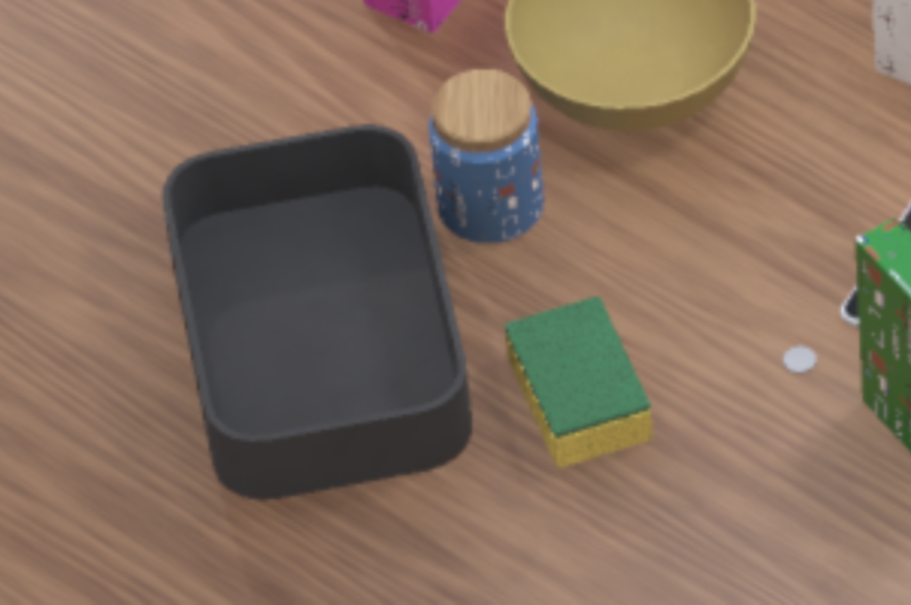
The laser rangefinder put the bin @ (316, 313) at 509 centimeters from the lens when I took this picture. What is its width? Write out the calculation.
Distance ≈ 509.0 cm (as stated)
Edge pixels: (190, 336), (445, 285)
Apparent span = √((445 - 190)² + (336 - 285)²) = 260 px
Focal length ≈ 7110 px
Real span = distance · apparent span / focal length = 509.0 · 260 / 7110 = 18.6 cm
